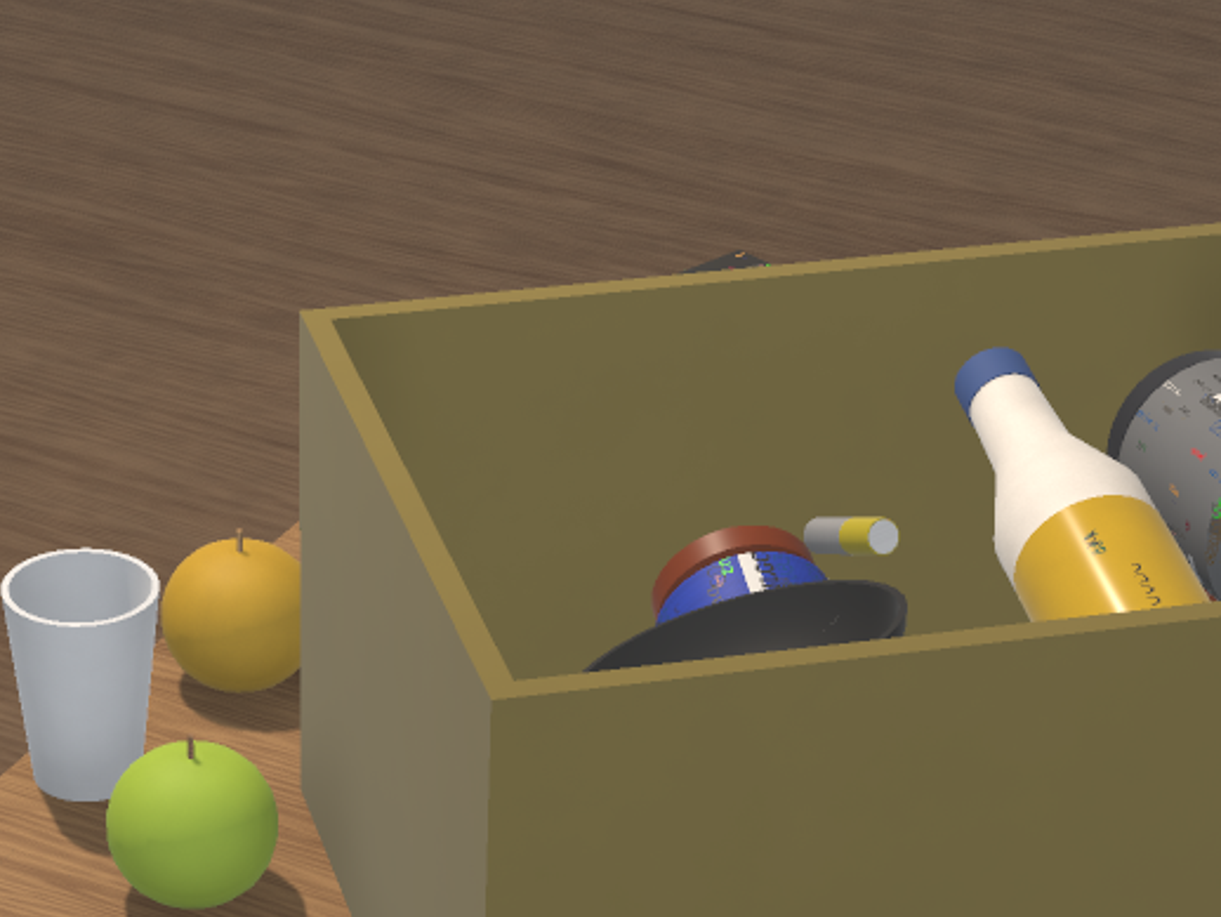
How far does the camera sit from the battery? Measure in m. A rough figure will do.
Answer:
1.5
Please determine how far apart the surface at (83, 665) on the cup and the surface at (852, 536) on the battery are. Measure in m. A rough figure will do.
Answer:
0.3
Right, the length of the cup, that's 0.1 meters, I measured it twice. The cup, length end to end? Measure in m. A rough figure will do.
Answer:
0.1
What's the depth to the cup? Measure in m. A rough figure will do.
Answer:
1.5
